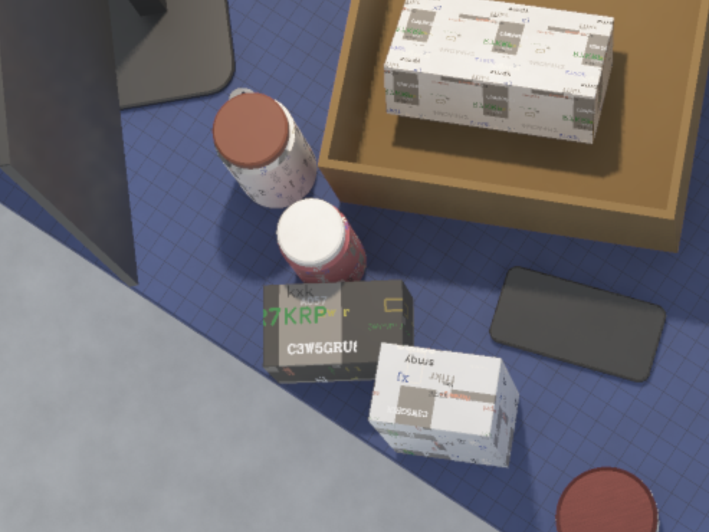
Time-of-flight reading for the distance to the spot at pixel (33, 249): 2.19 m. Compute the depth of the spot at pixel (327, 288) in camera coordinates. 1.59 m.
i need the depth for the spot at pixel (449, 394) 1.5 m.
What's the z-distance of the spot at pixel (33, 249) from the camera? 2.19 m.
